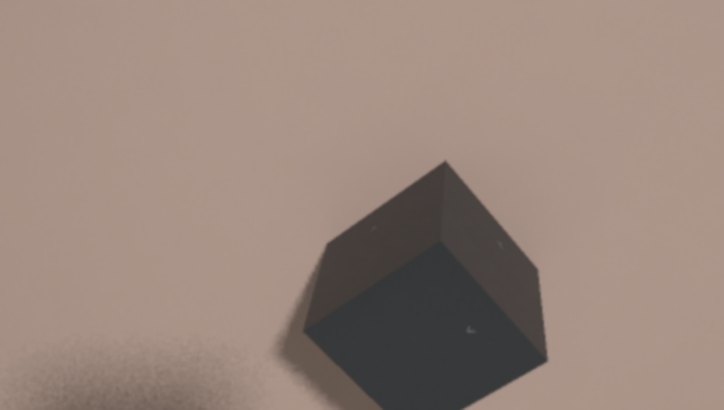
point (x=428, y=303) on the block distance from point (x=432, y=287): 0.3 cm.
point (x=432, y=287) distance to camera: 15.9 cm.
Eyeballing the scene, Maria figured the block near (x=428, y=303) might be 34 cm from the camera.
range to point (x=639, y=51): 16.8 cm.
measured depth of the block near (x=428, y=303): 16 cm.
